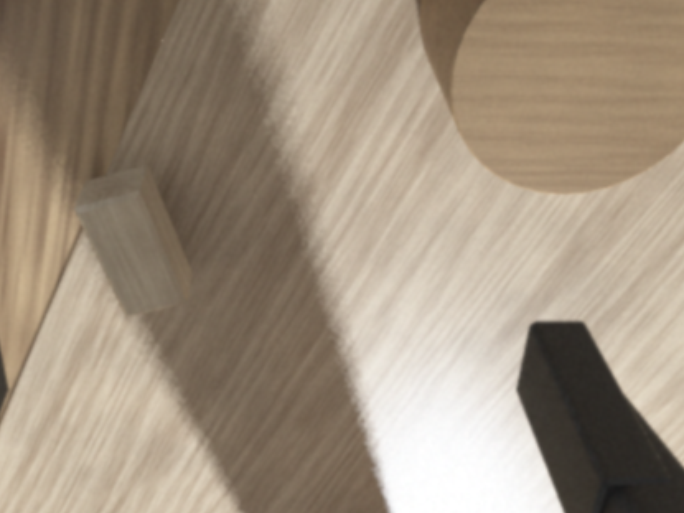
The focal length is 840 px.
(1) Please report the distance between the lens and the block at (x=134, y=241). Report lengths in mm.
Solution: 225 millimeters
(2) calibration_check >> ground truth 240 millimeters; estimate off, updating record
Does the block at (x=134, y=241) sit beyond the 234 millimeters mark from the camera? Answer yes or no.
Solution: Yes
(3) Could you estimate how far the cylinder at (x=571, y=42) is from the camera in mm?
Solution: 185 millimeters
